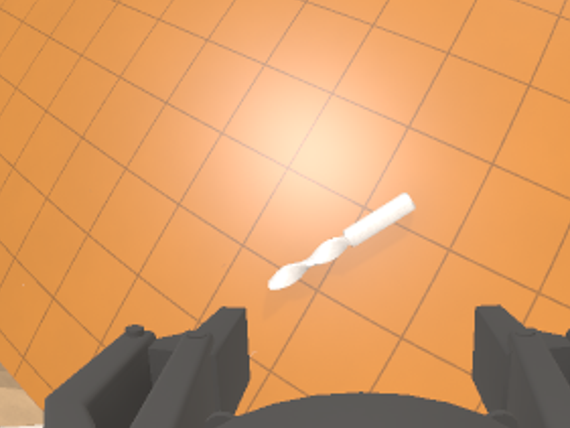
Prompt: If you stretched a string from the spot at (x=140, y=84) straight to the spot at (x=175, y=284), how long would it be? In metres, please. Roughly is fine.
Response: ~0.13m

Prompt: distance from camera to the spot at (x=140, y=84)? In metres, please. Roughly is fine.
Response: ~0.34m

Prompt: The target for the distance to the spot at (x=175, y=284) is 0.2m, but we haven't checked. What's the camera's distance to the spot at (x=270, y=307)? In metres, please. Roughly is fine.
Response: ~0.28m

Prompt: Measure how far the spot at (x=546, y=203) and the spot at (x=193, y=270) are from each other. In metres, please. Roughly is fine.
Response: ~0.19m

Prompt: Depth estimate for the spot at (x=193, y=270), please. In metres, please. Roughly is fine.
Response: ~0.3m

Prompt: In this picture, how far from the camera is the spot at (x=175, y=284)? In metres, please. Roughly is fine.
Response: ~0.3m

